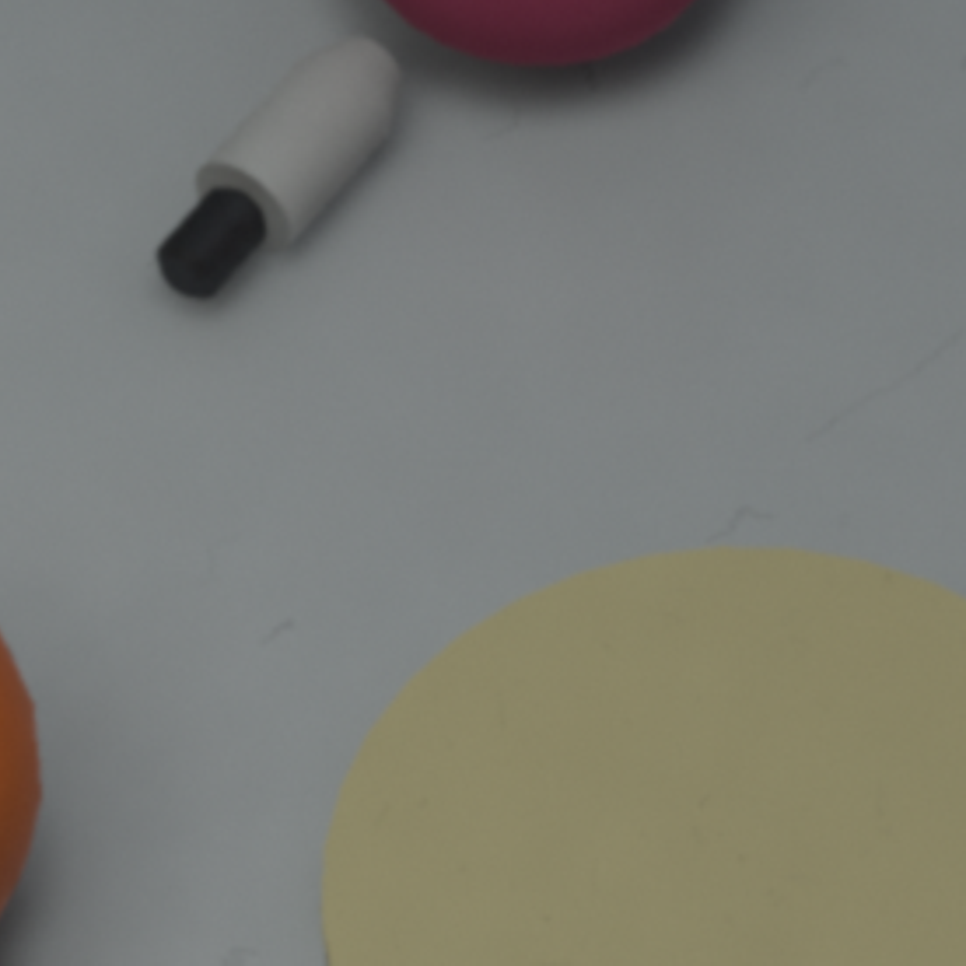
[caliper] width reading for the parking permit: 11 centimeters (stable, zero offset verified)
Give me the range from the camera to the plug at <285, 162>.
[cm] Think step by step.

Actual span ≈ 1.5 cm
Edge pixels: (234, 129), (319, 207)
Span in pixels = √((319 − 234)² + (207 − 129)²) = 115 px
Focal length ≈ 8600 px
Distance = focal length × actual span / span in pixels = 8600 × 1.5 / 115 = 112.2 cm
